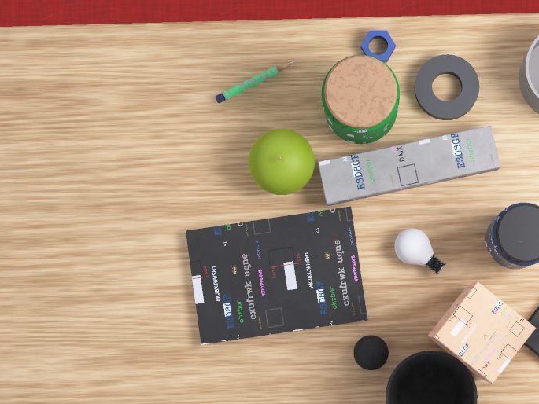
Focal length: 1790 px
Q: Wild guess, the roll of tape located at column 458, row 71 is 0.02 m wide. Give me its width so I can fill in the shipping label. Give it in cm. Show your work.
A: Distance from the camera ~ 188.5 cm
Opposite edges: (415, 87), (478, 87)
Size in the image = 478 - 415 = 63 px
Actual size = distance from the camera * size in the image / focal length = 188.5 * 63 / 1790 = 6.6 cm
